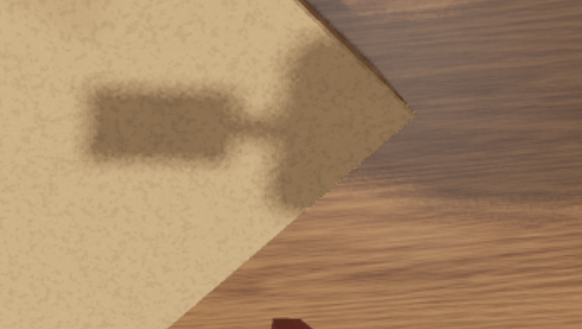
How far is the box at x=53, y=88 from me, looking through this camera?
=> approx. 19.7 cm
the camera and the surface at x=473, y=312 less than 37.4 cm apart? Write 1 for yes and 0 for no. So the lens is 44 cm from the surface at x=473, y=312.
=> 0
